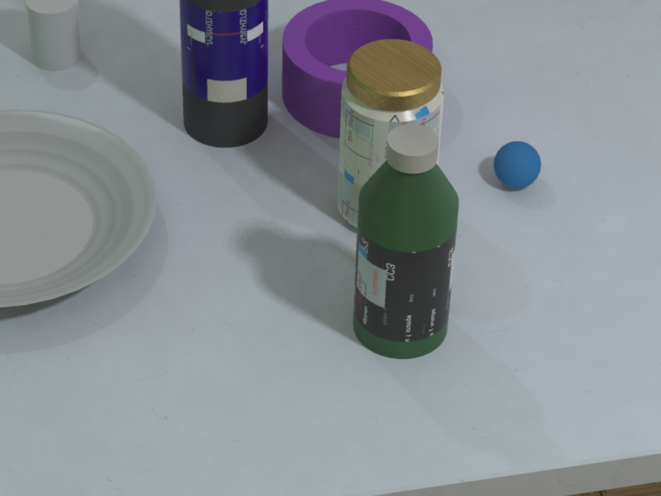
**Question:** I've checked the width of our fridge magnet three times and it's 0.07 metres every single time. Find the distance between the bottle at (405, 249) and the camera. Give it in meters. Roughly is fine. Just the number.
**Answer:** 1.12

